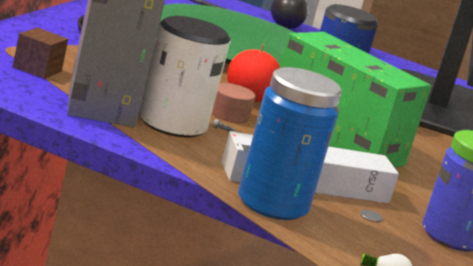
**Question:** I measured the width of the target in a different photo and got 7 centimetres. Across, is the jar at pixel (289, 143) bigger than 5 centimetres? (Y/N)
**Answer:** Y

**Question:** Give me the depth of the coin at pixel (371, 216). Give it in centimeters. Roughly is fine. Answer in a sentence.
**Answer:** The z-distance from the camera to the coin at pixel (371, 216) is 108 centimetres.

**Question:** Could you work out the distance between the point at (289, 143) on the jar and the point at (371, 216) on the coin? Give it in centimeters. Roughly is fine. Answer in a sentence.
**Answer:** Taking depth into account, the point at (289, 143) on the jar and the point at (371, 216) on the coin are 14 centimetres apart.

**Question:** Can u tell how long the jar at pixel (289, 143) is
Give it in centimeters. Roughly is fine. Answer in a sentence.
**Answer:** The span of the jar at pixel (289, 143) along its longest direction is 14 centimetres.

